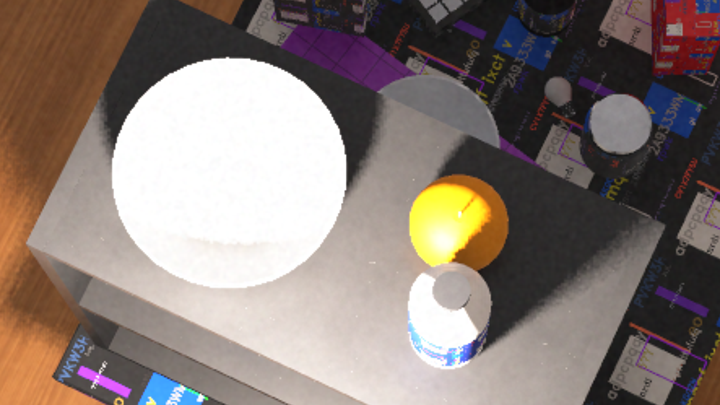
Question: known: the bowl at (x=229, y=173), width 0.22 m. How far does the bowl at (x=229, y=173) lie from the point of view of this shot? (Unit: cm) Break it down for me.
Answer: Actual size ≈ 22.0 cm, as given
Edges: (112, 173), (345, 173)
Size in pixels = 345 − 112 = 233 px
Focal length ≈ 2950 px
Distance = focal length × actual size ÷ size in pixels = 2950 × 22.0 ÷ 233 = 278.5 cm
